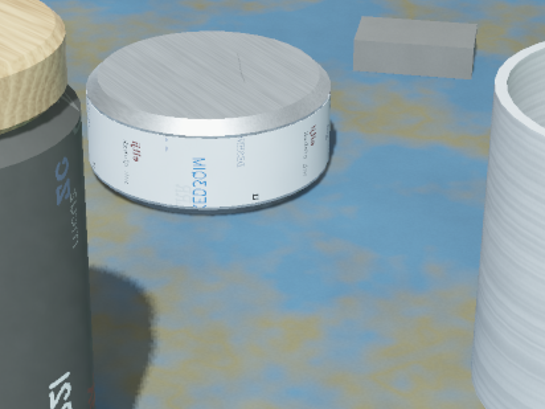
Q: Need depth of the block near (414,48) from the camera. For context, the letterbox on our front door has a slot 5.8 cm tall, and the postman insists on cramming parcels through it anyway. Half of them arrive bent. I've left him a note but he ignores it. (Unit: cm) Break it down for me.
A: Actual size ~ 4.7 cm
Edges: (355, 42), (473, 51)
Size in the image = sqrt((473 - 355)**2 + (51 - 42)**2) = 118 px
Focal length ~ 1520 px
Depth = focal length * actual size / size in the image = 1520 * 4.7 / 118 = 60.5 cm
